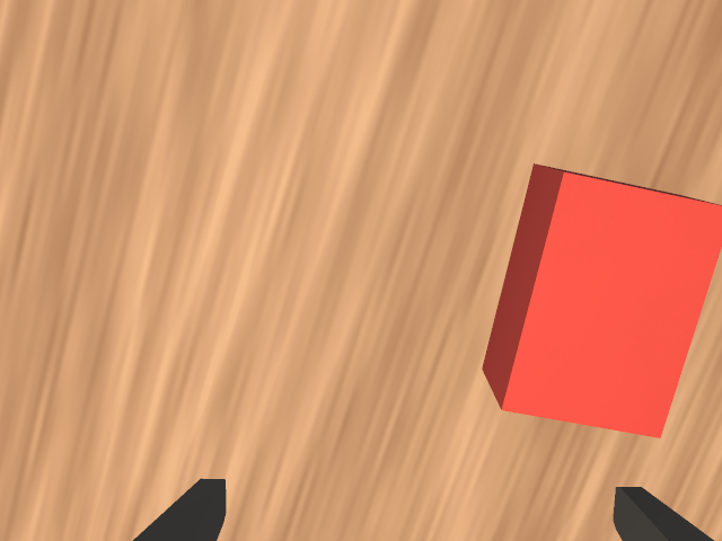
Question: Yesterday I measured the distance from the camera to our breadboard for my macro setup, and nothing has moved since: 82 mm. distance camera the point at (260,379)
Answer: approximately 162 mm

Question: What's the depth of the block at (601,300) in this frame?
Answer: approximately 133 mm

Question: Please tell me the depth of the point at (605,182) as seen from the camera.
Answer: approximately 128 mm

